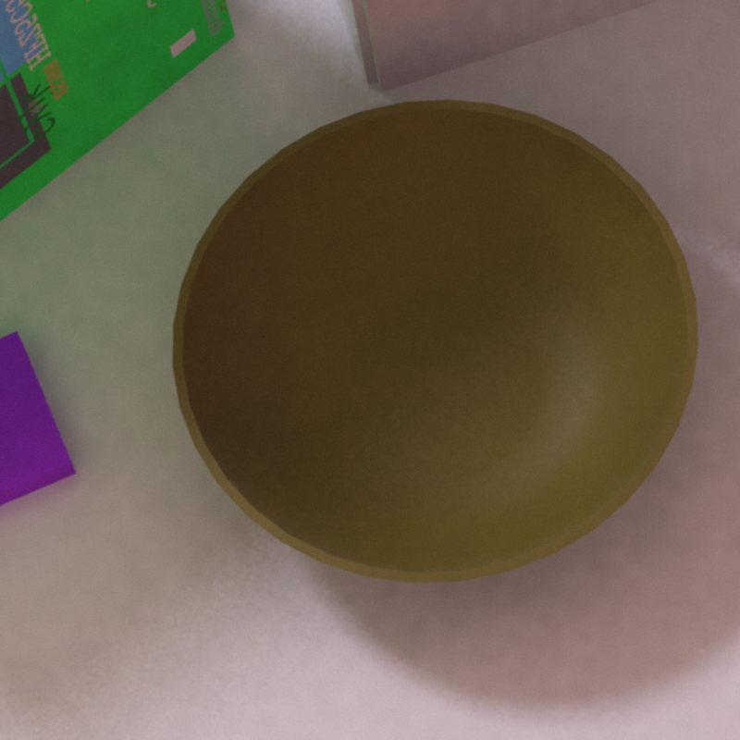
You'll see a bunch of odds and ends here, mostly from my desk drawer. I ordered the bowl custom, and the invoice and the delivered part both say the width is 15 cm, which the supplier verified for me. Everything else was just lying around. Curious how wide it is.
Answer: 15 cm
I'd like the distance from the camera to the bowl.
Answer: It's 92.6 cm away.
